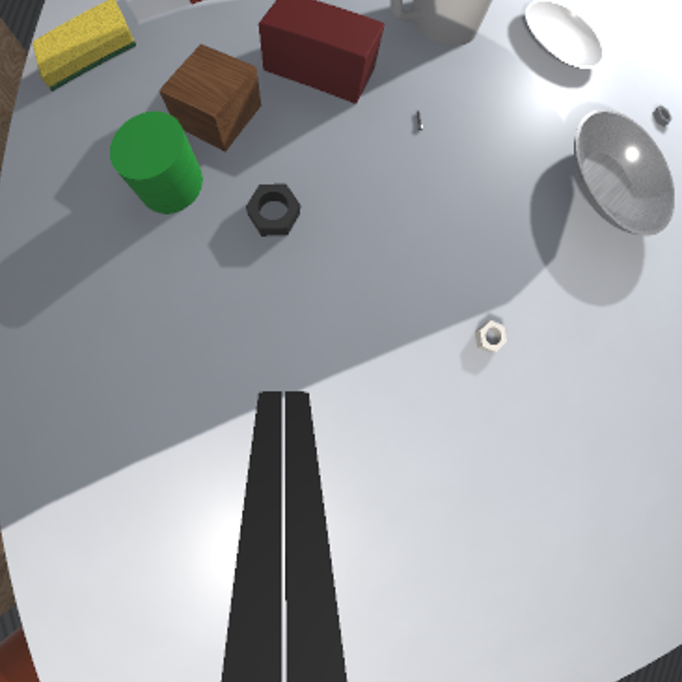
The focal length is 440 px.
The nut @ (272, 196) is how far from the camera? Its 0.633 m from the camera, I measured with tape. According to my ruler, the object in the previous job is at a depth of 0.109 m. 0.633 m.
